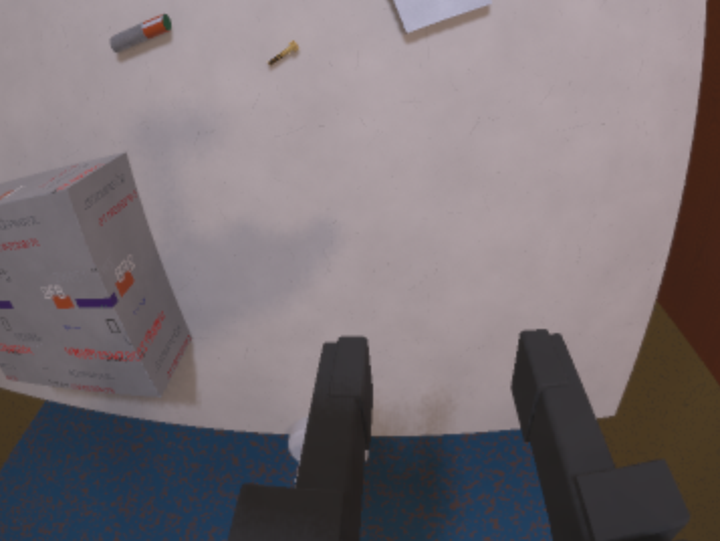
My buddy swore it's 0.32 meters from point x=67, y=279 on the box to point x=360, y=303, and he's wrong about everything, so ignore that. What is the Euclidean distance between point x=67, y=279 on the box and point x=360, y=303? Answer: Approximately 0.245 meters.
